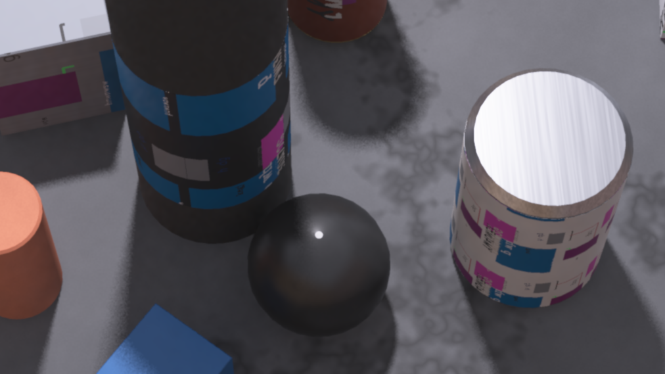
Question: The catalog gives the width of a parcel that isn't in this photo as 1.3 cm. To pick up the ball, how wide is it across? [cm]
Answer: 6.5

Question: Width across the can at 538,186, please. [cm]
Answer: 7.1

